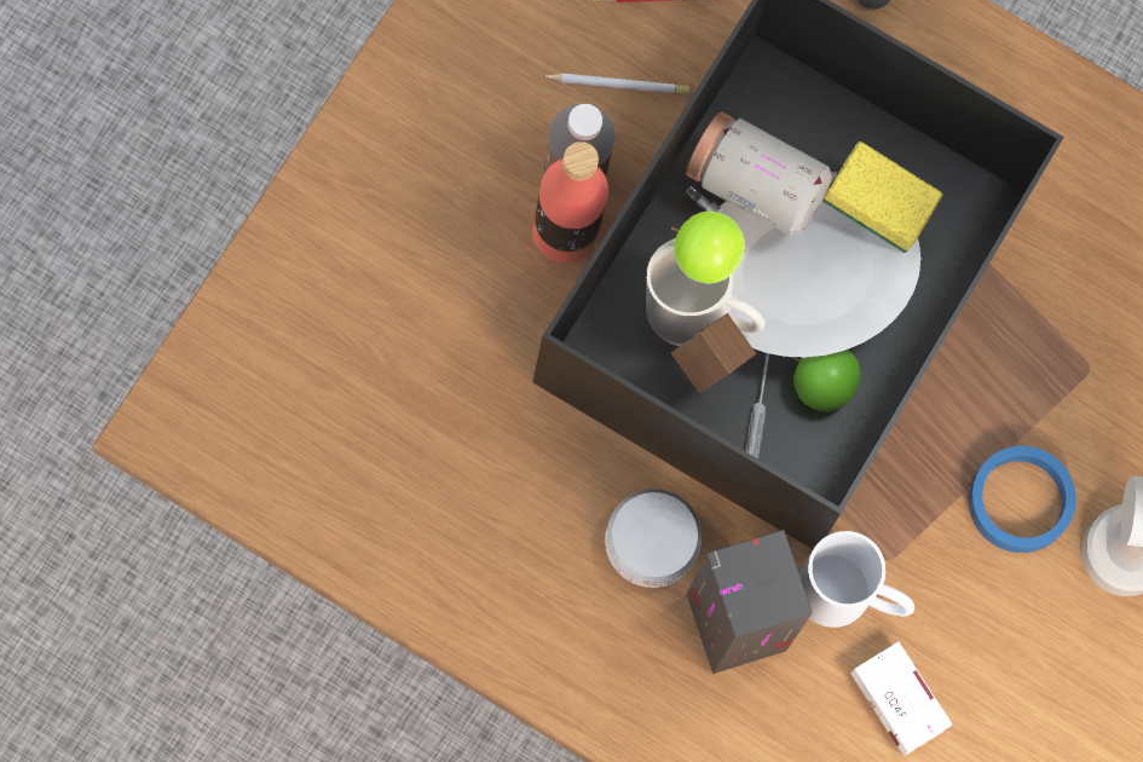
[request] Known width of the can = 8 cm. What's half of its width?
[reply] 4 cm
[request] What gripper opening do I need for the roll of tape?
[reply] approximately 9 cm
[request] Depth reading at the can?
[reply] approximately 322 cm
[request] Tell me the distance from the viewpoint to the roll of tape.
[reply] approximately 327 cm
